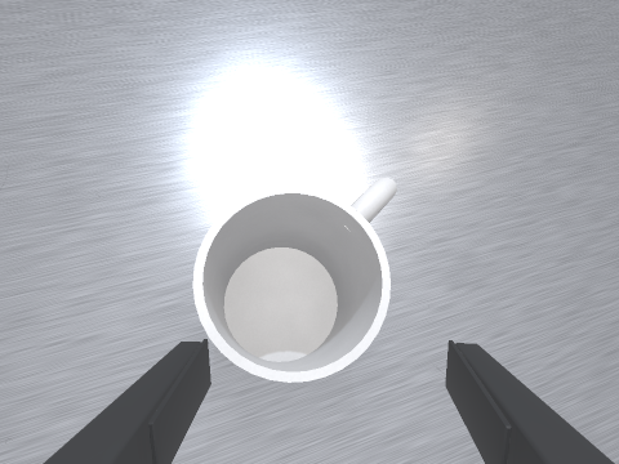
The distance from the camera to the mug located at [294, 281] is 7.6 inches.
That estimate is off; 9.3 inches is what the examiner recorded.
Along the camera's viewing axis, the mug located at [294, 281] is 9.3 inches out.
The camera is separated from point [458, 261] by 10.3 inches.
